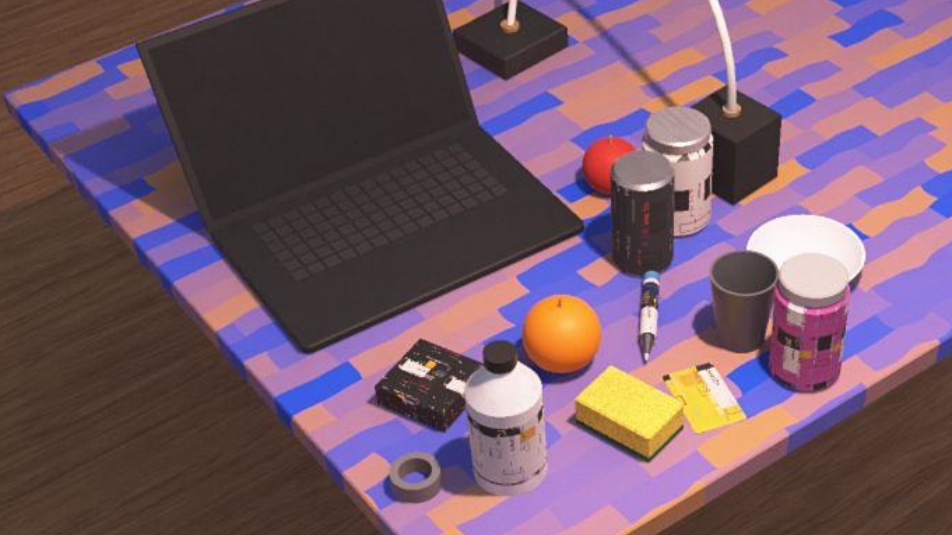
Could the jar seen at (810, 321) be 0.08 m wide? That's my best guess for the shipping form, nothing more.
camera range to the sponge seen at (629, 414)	1.52 m.
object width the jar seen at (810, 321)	0.07 m.
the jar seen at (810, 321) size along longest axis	0.14 m.
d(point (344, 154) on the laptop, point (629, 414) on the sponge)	0.52 m.
